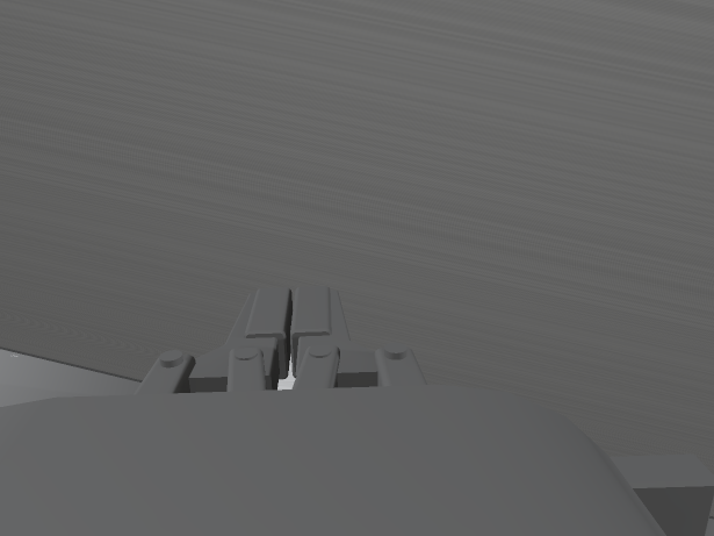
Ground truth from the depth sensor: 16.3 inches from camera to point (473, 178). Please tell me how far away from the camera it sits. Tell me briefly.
Depth: 16.3 inches.
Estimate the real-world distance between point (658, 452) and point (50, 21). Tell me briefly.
It comes to 36.2 inches.
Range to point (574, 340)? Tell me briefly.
23.8 inches from the camera.
